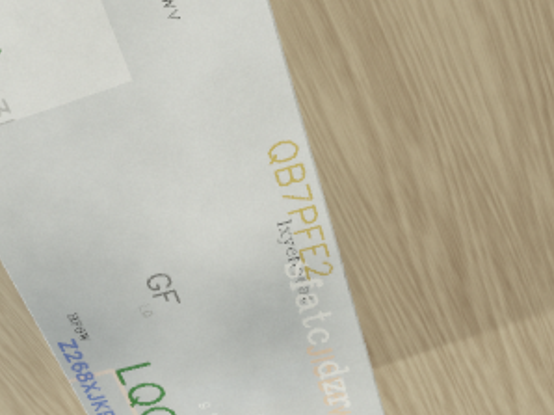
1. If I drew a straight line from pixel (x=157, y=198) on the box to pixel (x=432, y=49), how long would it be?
13.3 cm.
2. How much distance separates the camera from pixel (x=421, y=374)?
41.3 cm.
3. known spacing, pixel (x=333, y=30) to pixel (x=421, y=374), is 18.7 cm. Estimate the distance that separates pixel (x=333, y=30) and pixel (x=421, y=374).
18.7 cm.
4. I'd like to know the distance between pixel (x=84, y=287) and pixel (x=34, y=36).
9.3 cm.
